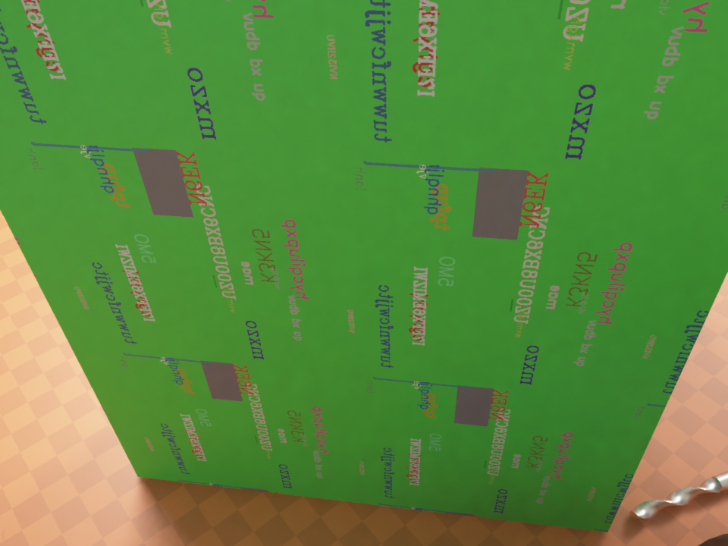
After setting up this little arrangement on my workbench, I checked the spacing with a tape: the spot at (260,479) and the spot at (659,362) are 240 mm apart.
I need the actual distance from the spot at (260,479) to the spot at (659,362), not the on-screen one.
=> Straight line: 240 mm.
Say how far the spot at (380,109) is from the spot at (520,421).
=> It comes to 182 mm.
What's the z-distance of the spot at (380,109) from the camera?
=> The depth is 233 mm.
